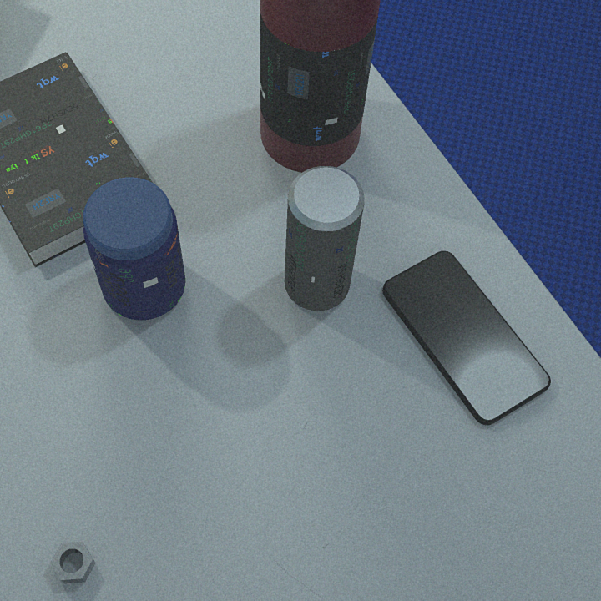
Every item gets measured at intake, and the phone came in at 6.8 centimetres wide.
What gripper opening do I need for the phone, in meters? 0.068 m.
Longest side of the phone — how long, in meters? Approximately 0.139 m.
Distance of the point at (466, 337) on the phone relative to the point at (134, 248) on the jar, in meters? Approximately 0.269 m.
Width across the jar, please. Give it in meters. Approximately 0.065 m.
